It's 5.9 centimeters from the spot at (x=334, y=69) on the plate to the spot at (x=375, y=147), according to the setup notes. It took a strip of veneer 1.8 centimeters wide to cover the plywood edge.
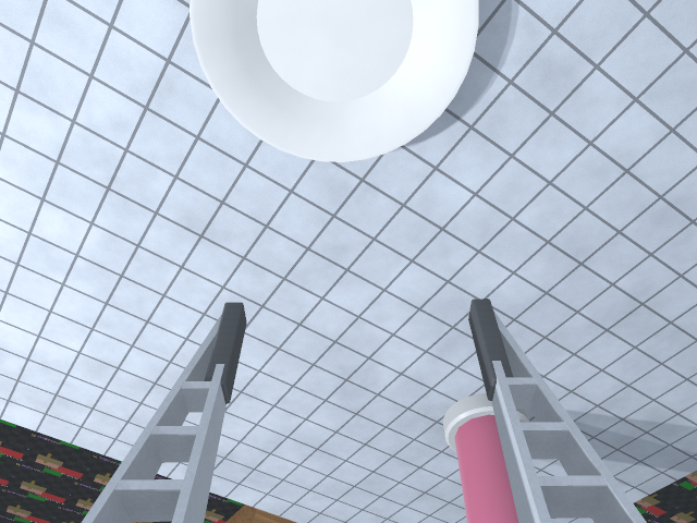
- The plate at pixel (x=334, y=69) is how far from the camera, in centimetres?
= 37
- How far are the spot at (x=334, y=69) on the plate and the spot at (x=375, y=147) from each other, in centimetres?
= 5.9
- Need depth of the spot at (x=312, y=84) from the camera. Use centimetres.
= 37.7
